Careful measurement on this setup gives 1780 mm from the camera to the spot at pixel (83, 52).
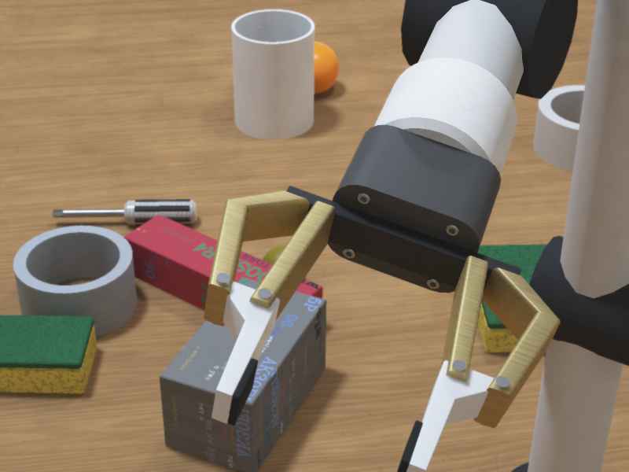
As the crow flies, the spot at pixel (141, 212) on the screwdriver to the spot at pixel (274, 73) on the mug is 273 mm.
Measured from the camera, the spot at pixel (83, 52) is 1780 mm away.
